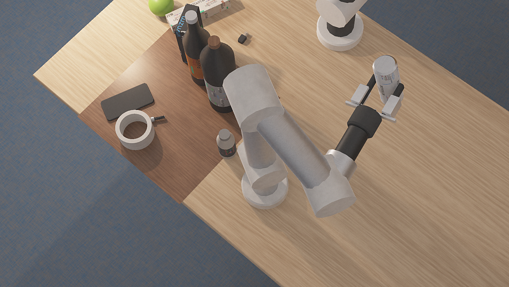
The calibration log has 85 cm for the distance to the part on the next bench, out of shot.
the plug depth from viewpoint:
212 cm
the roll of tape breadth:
10 cm
